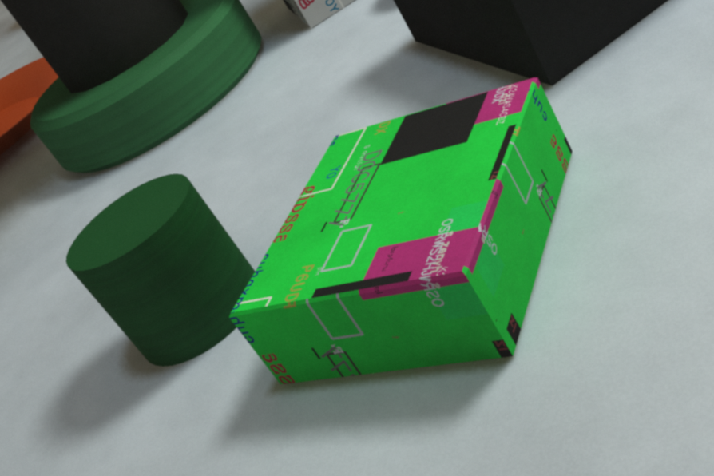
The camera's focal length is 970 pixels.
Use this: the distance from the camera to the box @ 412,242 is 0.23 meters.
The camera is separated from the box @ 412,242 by 0.23 meters.
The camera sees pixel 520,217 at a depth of 0.24 meters.
